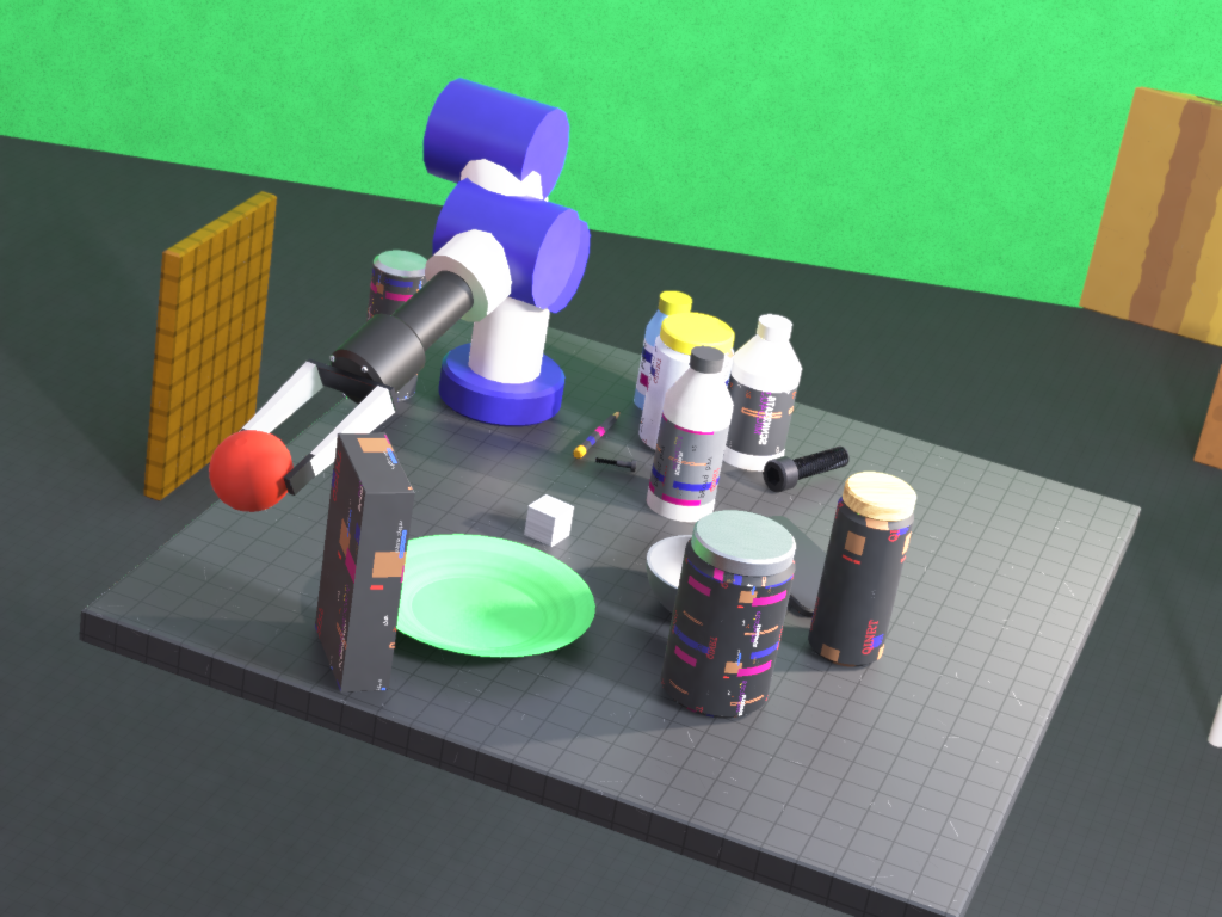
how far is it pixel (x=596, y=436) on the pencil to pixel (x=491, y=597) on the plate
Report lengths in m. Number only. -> 0.32
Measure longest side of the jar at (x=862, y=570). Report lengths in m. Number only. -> 0.16
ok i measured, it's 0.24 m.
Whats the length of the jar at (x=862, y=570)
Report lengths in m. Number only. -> 0.24
